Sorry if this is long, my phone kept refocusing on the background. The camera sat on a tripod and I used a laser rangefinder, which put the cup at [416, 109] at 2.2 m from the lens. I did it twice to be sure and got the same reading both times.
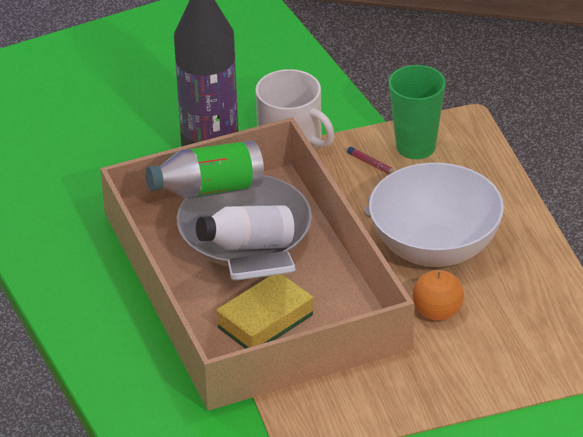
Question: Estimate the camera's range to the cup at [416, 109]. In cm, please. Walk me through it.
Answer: Depth = 220.0 cm (as stated)
So the depth is 220.0 cm.
